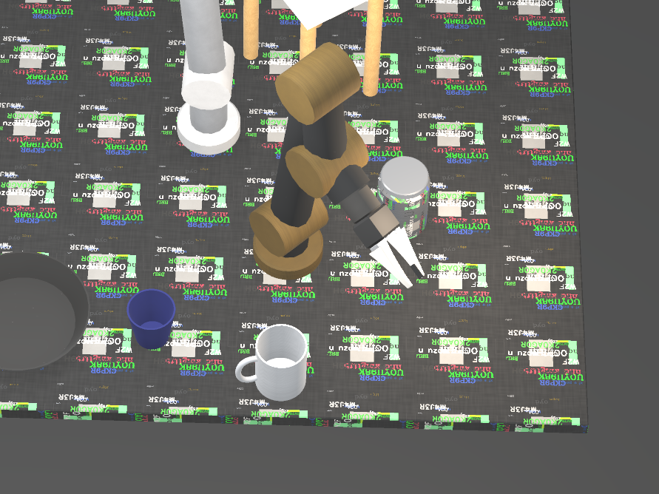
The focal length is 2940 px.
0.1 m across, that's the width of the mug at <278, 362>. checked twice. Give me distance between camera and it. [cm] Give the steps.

Real span ≈ 10.0 cm (from the question)
Edges: (255, 346), (306, 378)
Span in the image = √((306 - 255)² + (378 - 346)²) = 60 px
Distance = focal length · real span / span in the image = 2940 · 10.0 / 60 = 490.0 cm
